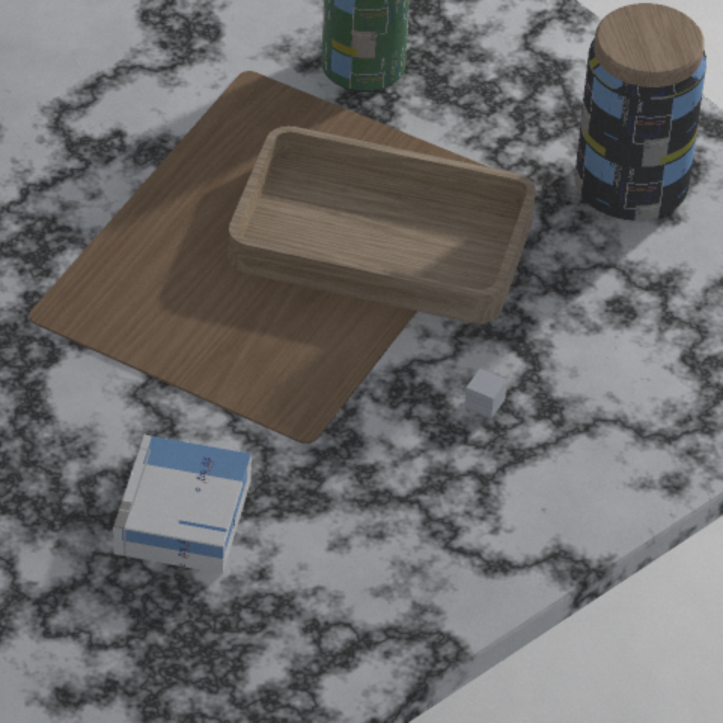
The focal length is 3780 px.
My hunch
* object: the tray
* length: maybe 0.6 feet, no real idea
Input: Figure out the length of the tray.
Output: Roughly 0.7 feet
